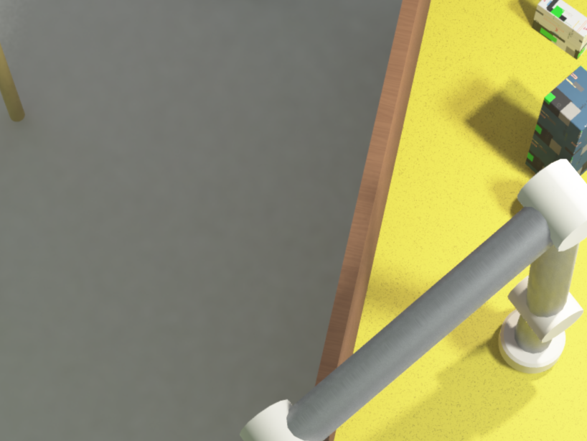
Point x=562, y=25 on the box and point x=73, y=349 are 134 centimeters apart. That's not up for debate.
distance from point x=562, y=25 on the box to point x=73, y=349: 134 centimeters.
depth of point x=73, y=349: 378 centimeters.
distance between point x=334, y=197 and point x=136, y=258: 47 centimeters.
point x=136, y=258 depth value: 386 centimeters.
